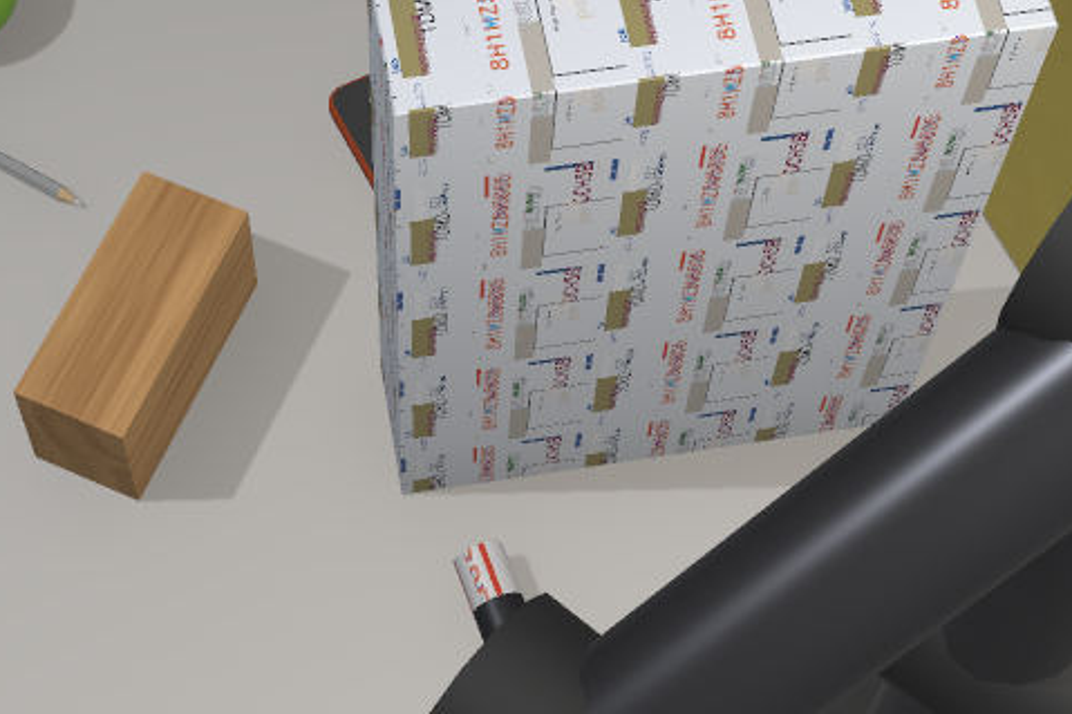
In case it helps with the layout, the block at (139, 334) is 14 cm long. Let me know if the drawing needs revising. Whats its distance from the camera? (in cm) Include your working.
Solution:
Physical span = 14.0 cm, as given
Opposite edges: (64, 468), (212, 197)
Span in pixels = √((212 - 64)² + (468 - 197)²) = 309 px
Focal length ≈ 2420 px
Distance = focal length · physical span / span in pixels = 2420 · 14.0 / 309 = 109.6 cm
